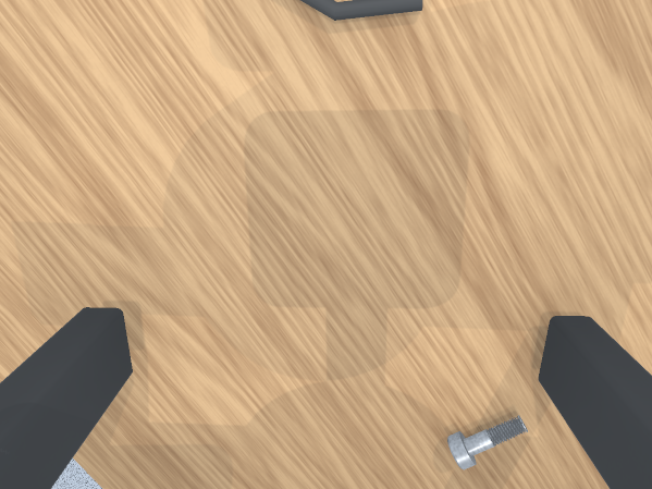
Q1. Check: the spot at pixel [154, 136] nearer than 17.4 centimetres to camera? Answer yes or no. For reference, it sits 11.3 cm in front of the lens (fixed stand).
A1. Yes

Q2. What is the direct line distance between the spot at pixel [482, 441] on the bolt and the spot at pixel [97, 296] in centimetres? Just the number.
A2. 11.6

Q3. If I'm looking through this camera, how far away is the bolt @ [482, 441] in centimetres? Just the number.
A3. 12.8

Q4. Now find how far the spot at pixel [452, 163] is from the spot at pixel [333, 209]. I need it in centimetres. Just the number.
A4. 3.1

